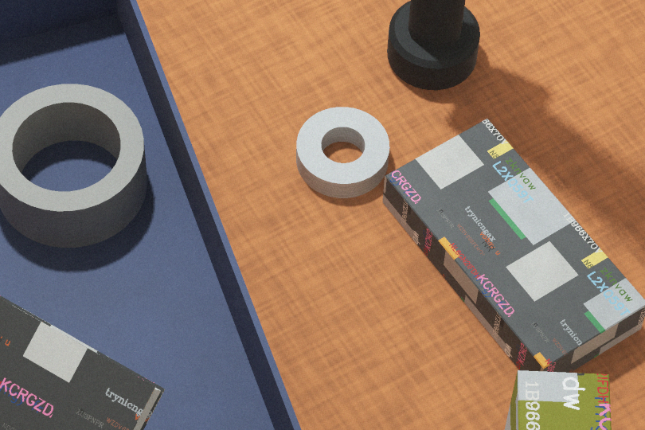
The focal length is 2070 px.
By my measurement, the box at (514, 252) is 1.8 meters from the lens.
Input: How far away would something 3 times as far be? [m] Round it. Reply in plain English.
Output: That comes to 5.4 meters.
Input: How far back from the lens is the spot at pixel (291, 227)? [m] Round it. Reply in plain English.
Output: The camera is 1.9 meters from the spot at pixel (291, 227).
